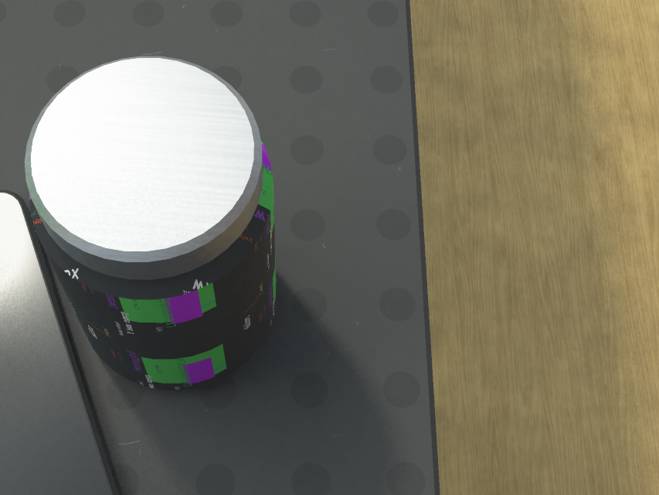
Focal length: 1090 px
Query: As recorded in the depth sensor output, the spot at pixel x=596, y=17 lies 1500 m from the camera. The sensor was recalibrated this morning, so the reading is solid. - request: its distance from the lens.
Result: It looks closer to 1528 mm, so I'd double-check that 1500 m.
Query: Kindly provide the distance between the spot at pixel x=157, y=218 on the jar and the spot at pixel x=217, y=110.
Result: 34 mm
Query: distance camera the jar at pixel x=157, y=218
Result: 271 mm
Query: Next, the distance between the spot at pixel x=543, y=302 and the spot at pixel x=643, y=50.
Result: 411 mm
